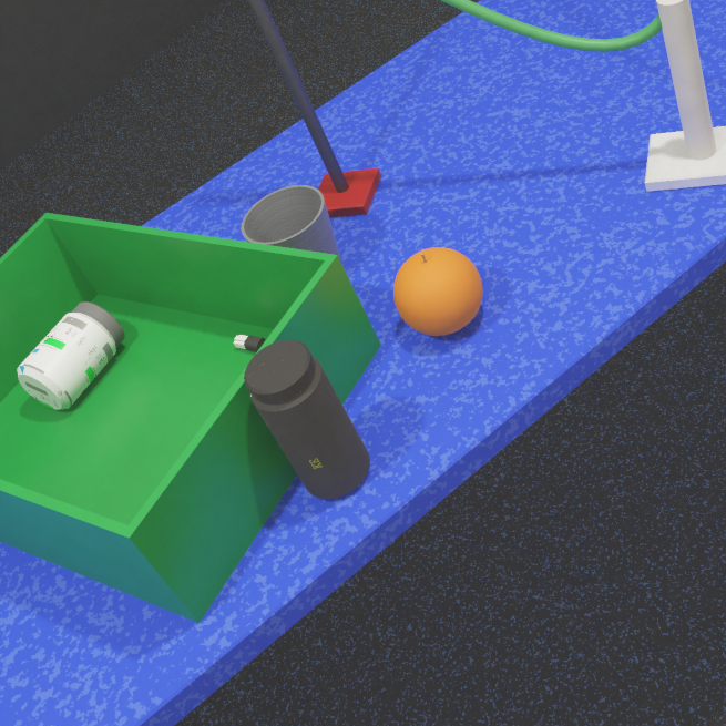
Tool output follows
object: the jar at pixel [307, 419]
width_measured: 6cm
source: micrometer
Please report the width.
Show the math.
Real size ≈ 6.0 cm, as given
No estimate is needed, so the answer is 6.0 cm.
